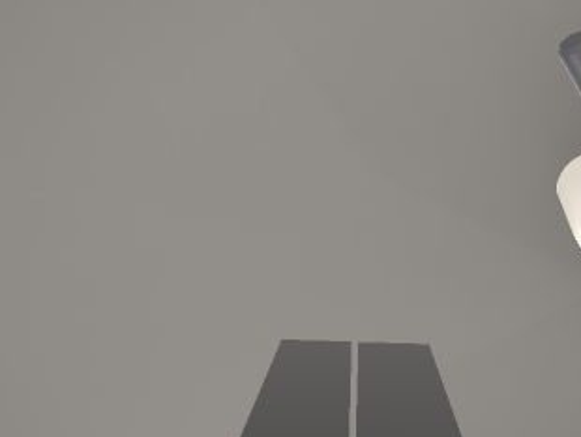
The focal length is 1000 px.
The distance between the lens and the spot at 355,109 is 0.124 m.
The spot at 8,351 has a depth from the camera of 0.146 m.
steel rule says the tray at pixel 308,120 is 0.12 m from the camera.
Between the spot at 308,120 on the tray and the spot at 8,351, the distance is 0.054 m.
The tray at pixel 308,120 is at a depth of 0.12 m.
